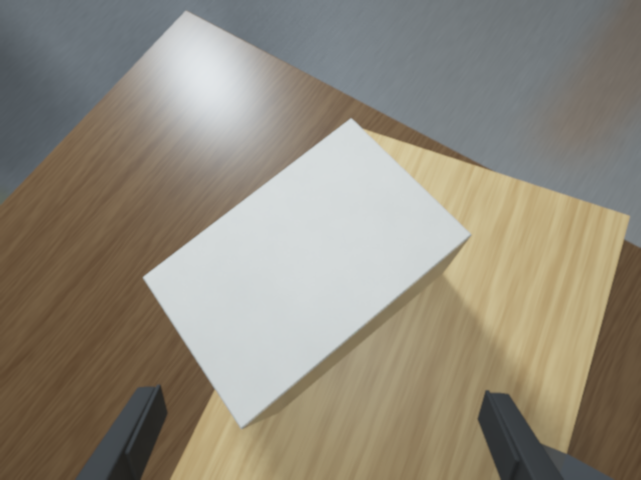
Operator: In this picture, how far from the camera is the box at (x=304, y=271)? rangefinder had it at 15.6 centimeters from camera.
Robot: 15.6 centimeters
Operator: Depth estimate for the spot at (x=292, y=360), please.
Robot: 14.6 centimeters
